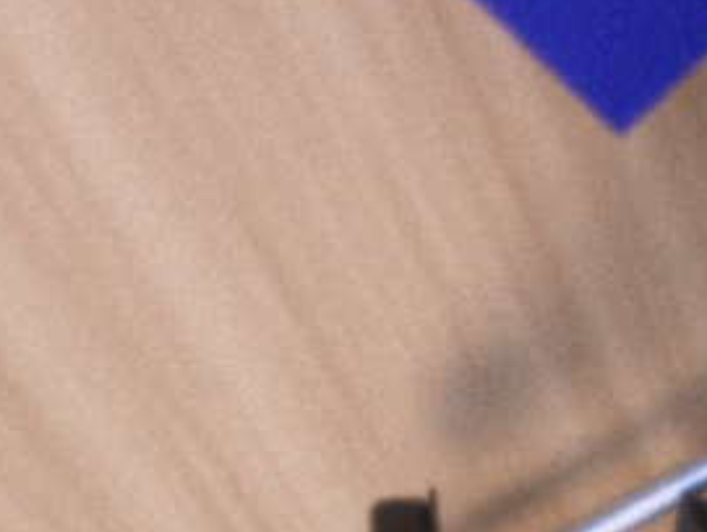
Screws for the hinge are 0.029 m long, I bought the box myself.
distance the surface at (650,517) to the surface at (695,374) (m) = 0.015
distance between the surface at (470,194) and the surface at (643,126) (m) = 0.016
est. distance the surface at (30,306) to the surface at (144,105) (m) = 0.025
